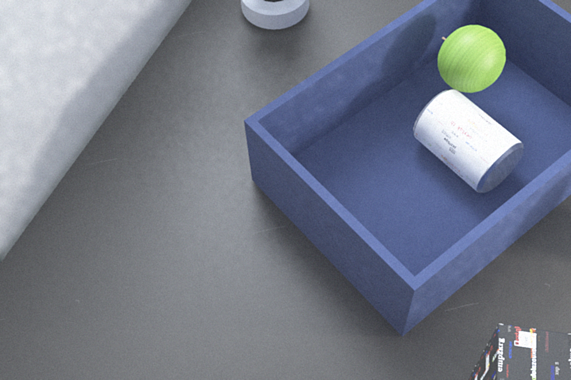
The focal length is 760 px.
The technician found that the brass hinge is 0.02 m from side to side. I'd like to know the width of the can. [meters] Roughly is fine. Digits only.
0.07
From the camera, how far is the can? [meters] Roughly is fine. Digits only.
0.85
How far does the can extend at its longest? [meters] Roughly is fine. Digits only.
0.12
